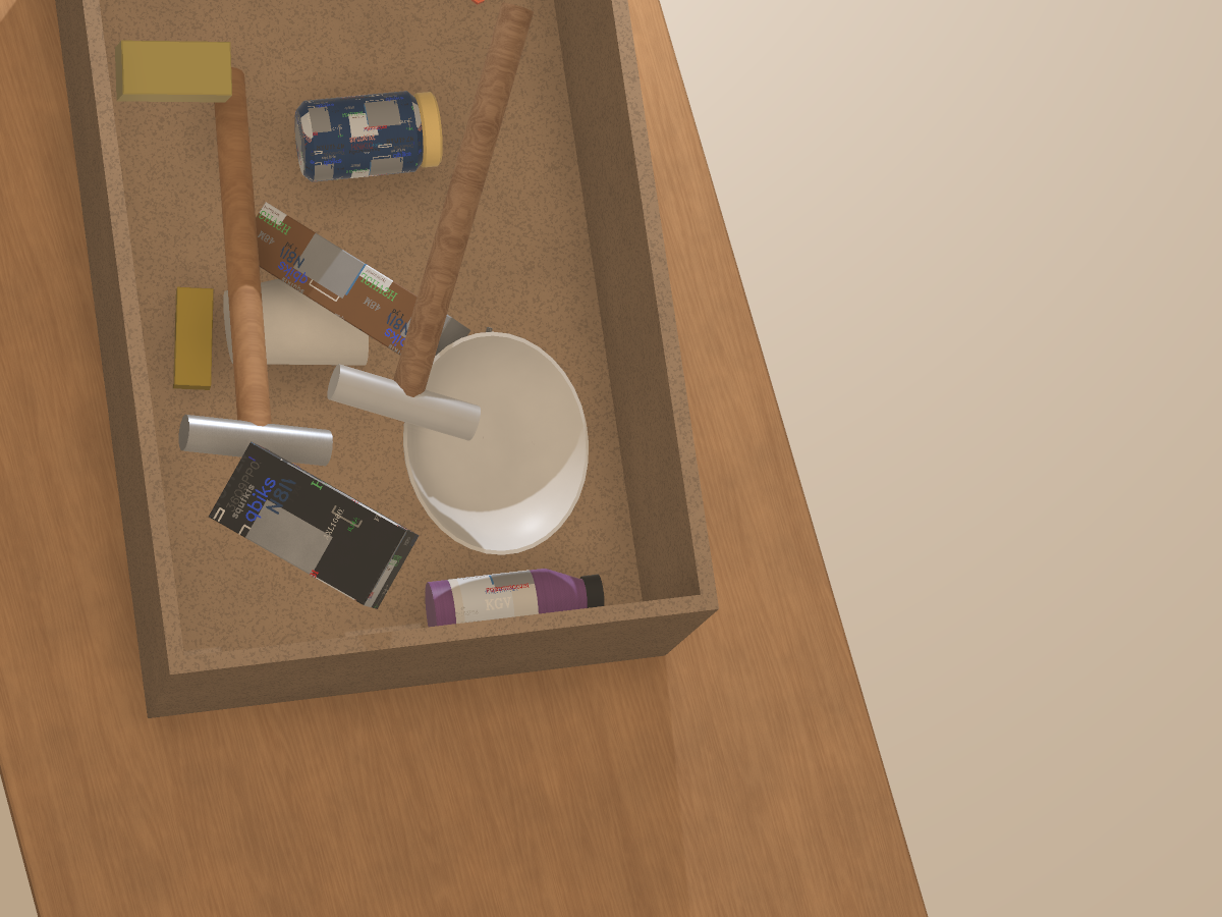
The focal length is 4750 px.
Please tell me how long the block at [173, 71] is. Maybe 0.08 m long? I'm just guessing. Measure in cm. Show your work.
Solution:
Distance ≈ 359.3 cm
Opposite edges: (116, 71), (230, 71)
Size in pixels = 230 − 116 = 114 px
Physical size = distance × size in pixels ÷ focal length = 359.3 × 114 ÷ 4750 = 8.6 cm
